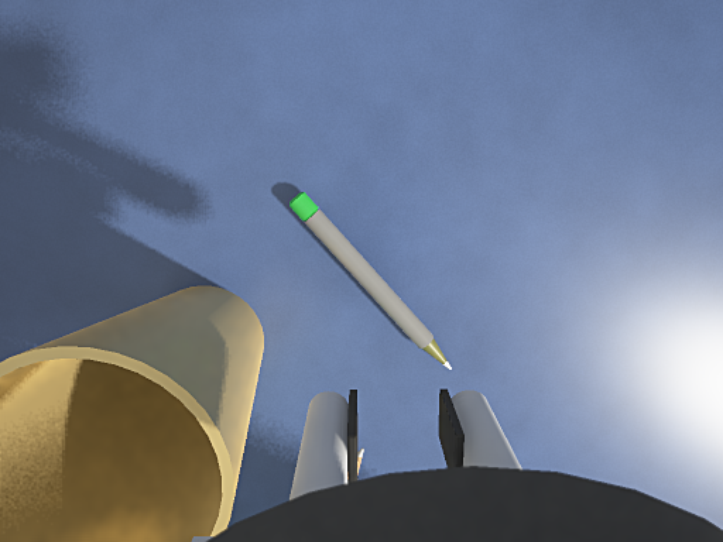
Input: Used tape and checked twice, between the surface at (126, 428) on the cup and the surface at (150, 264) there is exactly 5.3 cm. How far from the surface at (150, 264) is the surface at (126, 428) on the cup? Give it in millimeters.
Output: 53
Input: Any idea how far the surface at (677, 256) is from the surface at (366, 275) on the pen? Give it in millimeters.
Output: 107
